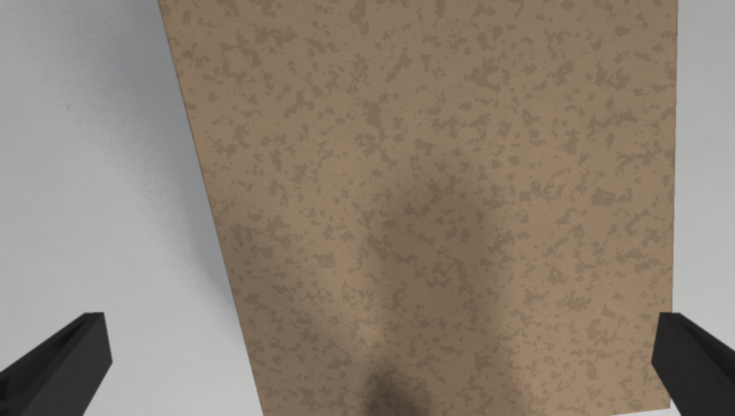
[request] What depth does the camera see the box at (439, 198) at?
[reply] Approximately 19.6 cm.
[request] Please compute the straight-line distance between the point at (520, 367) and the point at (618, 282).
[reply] Approximately 4.1 cm.
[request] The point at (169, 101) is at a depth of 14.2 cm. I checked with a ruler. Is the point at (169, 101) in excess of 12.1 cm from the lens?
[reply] Yes.
